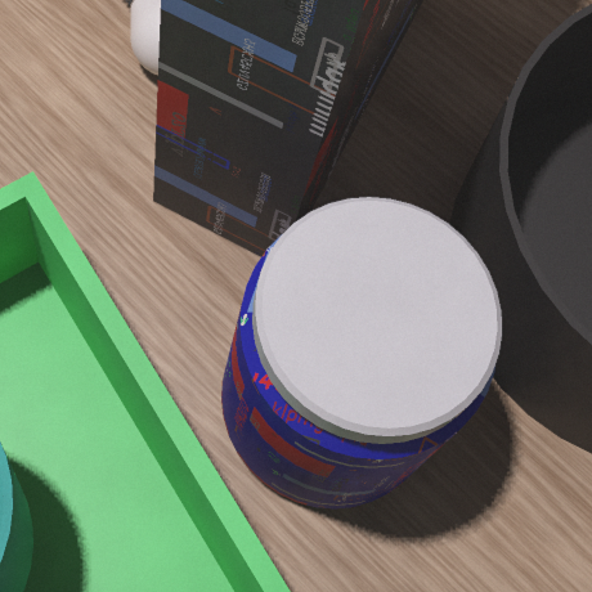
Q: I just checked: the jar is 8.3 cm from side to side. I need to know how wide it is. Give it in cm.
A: 8.3
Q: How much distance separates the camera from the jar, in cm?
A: 39.9
